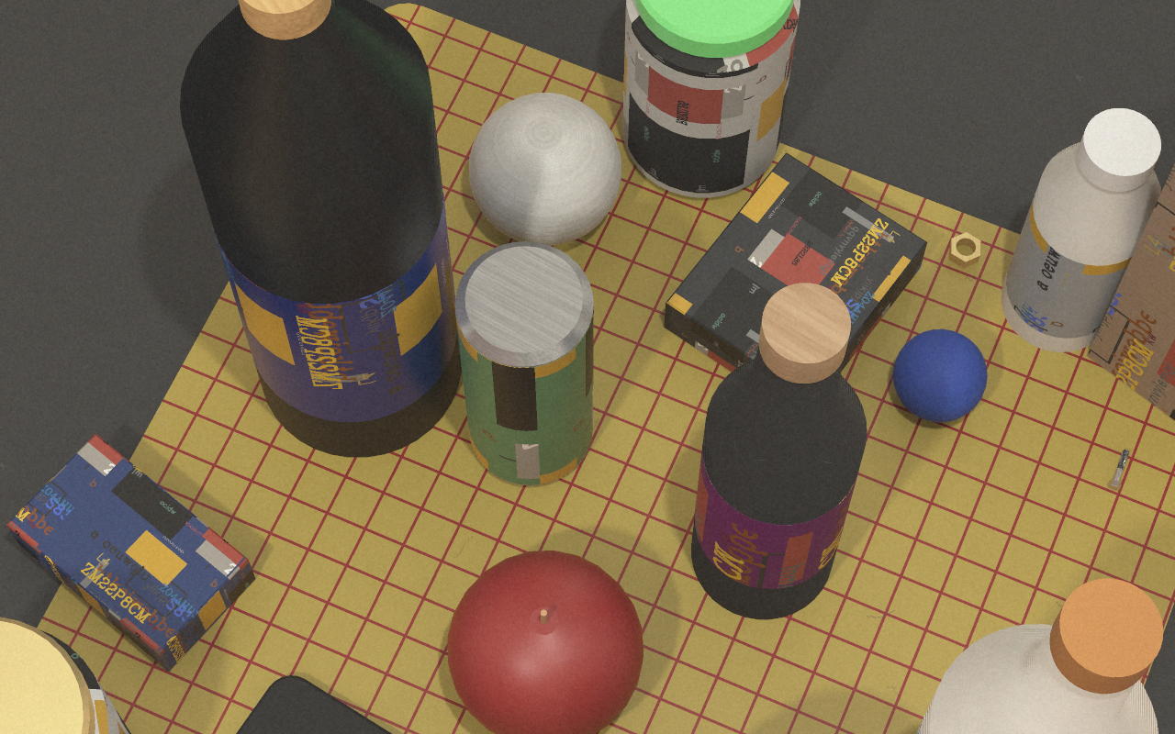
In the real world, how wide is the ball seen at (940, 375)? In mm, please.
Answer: Just about 39 mm.
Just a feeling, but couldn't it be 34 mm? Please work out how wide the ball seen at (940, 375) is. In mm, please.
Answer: Something like 39 mm.
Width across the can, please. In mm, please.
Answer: Roughly 51 mm.
